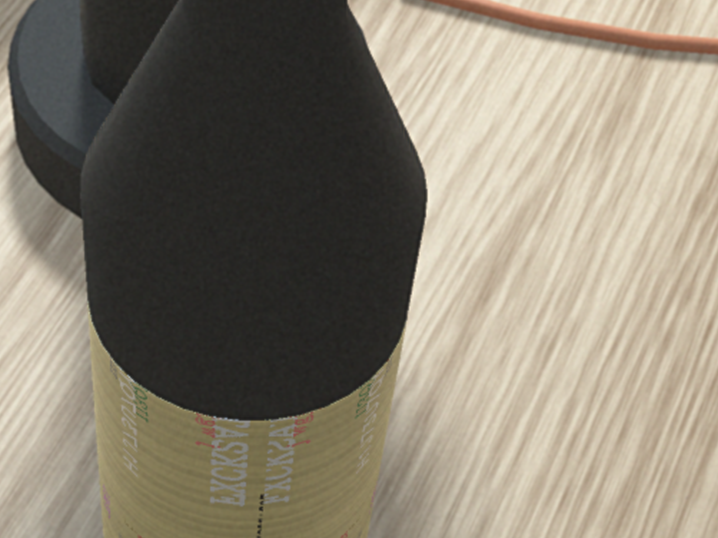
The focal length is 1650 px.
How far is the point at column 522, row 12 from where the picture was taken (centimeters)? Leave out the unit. 67.6
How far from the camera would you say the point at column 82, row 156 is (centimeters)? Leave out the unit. 56.9
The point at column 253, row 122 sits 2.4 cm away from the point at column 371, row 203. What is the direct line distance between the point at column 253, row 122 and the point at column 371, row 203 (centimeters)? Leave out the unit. 2.4
